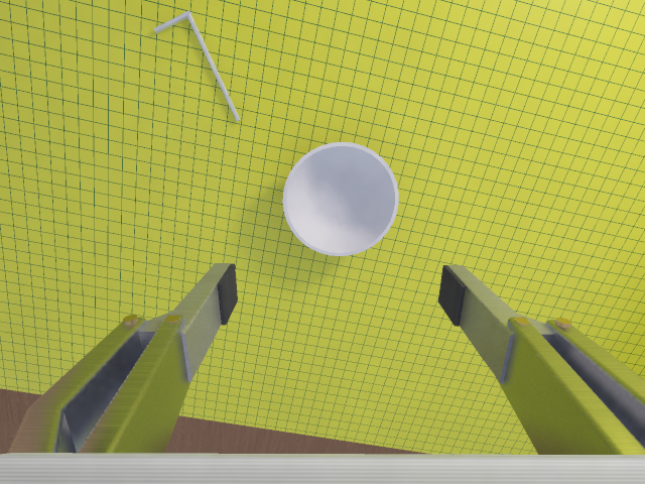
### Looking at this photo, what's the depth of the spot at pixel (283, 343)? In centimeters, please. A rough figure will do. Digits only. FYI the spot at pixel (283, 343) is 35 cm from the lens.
35

